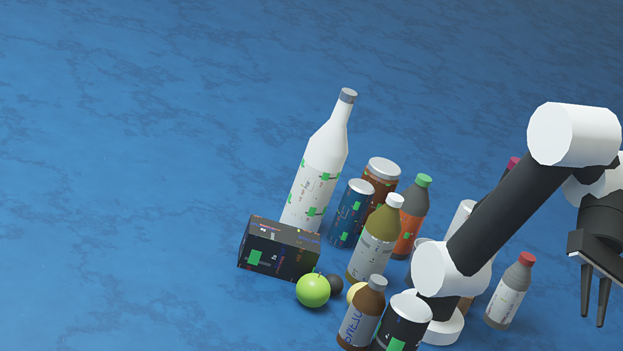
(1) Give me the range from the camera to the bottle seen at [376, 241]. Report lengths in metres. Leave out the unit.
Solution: 1.85
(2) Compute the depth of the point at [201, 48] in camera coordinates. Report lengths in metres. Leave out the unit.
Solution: 2.63
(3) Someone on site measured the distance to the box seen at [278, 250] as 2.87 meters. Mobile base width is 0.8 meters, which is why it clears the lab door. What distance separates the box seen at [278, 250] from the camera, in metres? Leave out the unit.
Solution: 2.87
